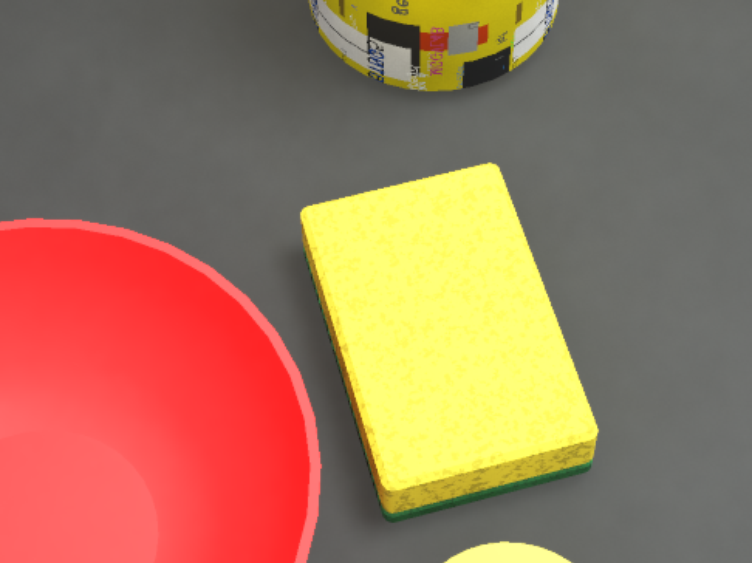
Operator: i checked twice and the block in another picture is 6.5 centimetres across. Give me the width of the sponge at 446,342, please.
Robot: About 6.8 centimetres across.
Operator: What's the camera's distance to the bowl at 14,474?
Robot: Close to 59.7 centimetres.
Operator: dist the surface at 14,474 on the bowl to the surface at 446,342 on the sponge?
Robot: Approximately 13.9 centimetres.
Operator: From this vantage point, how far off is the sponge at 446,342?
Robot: The sponge at 446,342 sits about 59.4 centimetres away.
